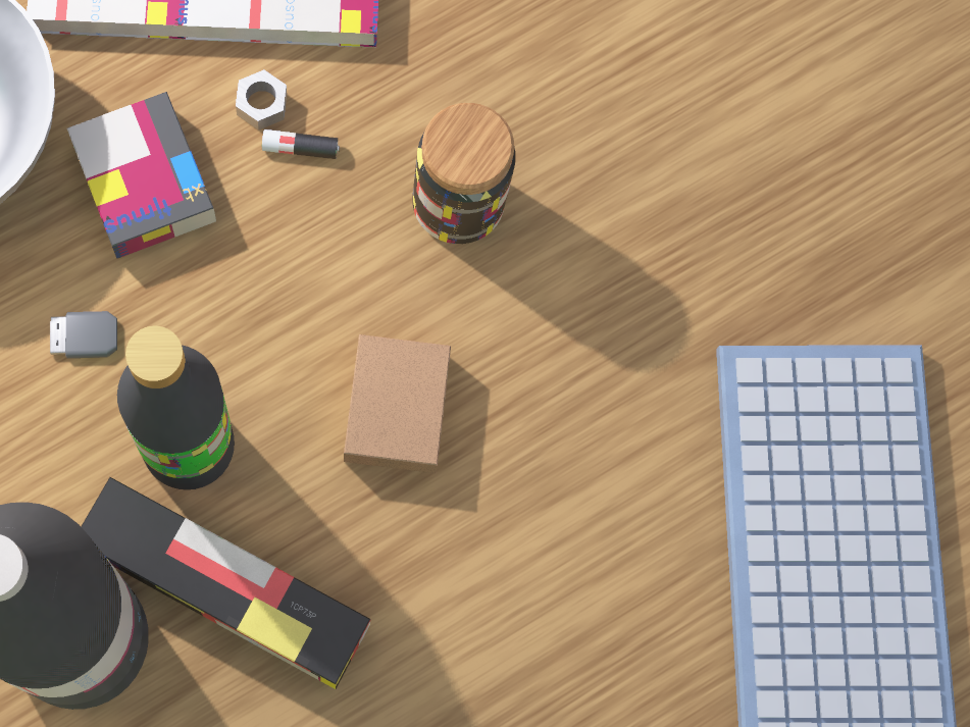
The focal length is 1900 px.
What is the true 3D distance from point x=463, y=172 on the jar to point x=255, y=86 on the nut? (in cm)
19.2
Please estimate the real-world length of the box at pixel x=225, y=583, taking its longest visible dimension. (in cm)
18.4
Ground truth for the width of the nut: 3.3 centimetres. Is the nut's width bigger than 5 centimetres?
nope
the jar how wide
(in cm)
5.9
